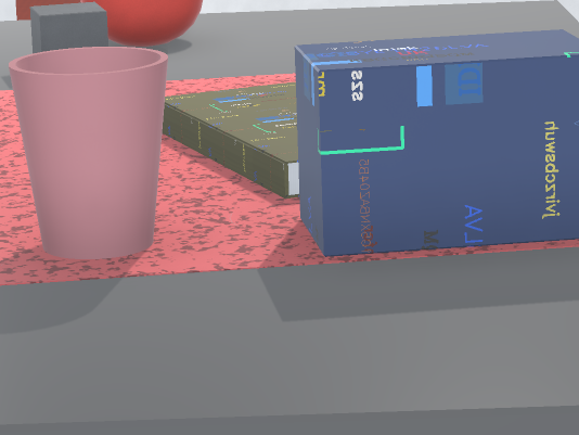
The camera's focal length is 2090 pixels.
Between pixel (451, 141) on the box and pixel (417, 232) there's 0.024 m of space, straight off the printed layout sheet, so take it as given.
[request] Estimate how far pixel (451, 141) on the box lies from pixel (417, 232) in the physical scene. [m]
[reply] 0.024 m
